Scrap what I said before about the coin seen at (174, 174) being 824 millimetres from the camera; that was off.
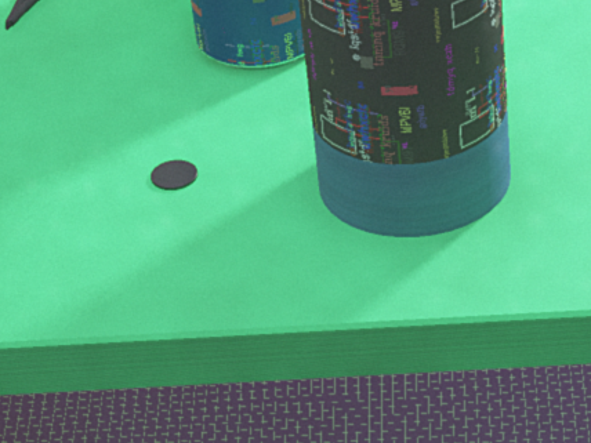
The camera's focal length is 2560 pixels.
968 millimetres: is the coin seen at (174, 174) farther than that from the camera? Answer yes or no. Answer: Yes.
